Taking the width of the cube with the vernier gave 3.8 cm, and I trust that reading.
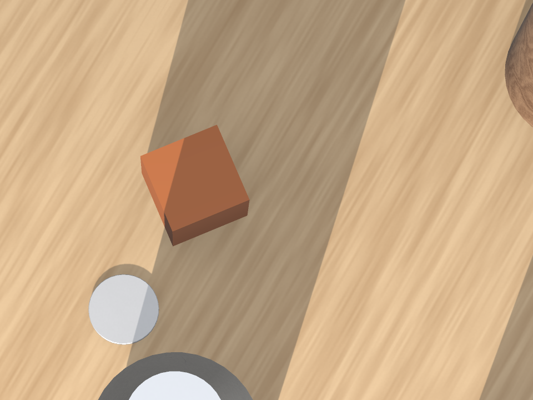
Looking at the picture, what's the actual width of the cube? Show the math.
Physical span = 3.8 cm (as stated)
So the width is 3.8 cm.
